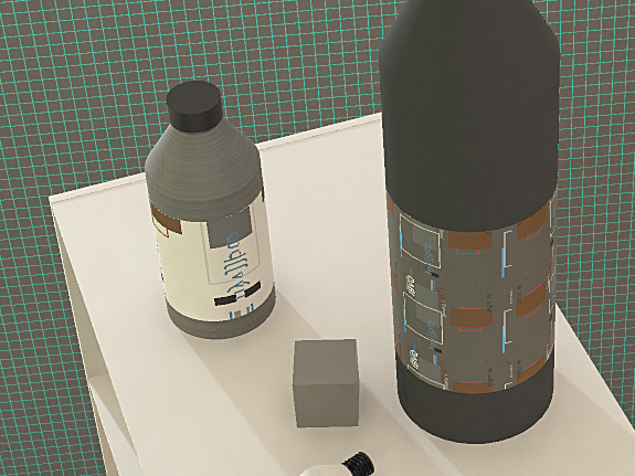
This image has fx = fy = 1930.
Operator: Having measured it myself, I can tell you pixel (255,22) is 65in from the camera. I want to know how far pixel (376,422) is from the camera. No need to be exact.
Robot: 42in
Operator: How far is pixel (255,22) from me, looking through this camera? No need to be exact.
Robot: 65in
